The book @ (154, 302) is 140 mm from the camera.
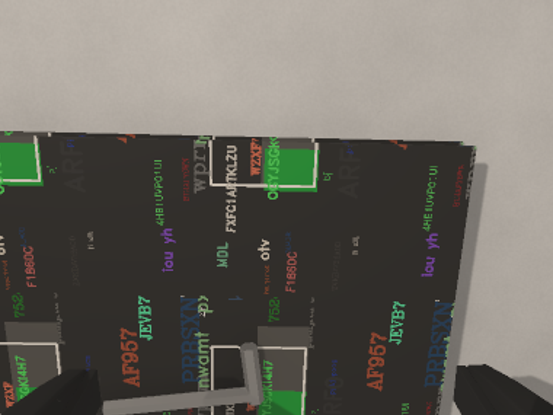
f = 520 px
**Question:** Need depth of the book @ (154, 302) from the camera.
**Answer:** 140 mm

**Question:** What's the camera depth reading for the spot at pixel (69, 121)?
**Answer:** Approximately 137 mm

